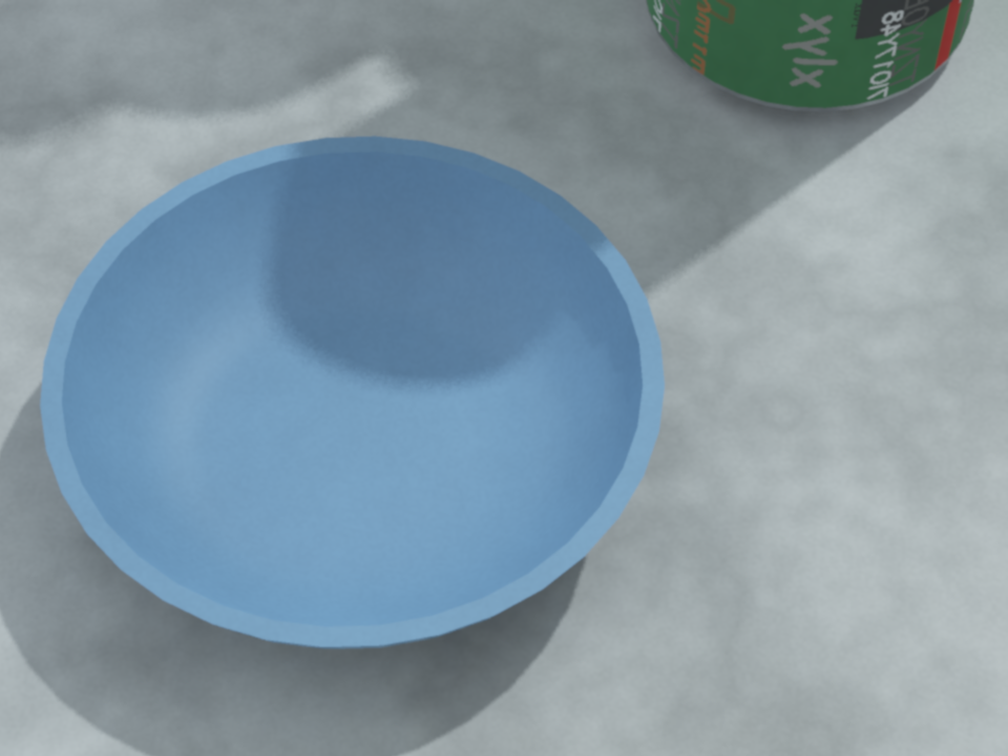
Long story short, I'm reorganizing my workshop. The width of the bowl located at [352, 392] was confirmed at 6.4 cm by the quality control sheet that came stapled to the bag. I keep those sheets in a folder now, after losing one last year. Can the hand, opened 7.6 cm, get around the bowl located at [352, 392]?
Yes
